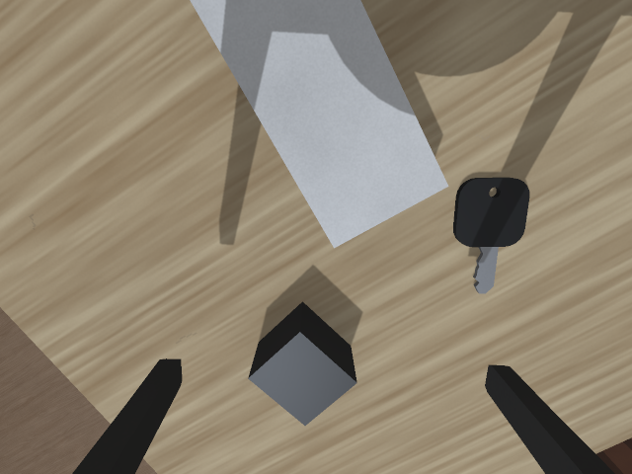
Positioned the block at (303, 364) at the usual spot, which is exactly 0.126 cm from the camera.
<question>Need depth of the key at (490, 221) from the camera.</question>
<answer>0.134 meters.</answer>
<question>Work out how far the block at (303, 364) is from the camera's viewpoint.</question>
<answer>I think there's been a mix-up: it looks like 0.126 meters, not 0.126 cm.</answer>
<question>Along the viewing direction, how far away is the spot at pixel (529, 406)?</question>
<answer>0.088 meters.</answer>
